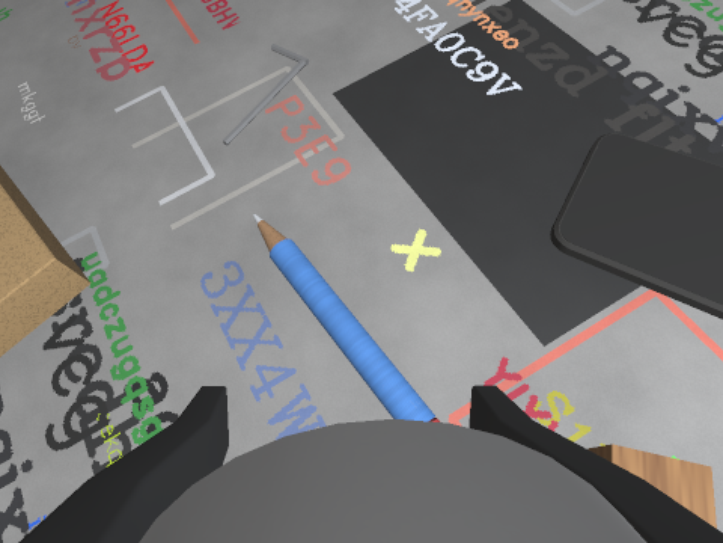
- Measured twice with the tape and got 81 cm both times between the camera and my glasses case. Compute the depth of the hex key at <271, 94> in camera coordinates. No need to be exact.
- approximately 27 cm
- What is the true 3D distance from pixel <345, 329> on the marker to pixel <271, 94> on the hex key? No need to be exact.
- approximately 16 cm
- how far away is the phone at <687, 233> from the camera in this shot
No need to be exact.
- approximately 21 cm
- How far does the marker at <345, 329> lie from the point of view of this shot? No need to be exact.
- approximately 19 cm
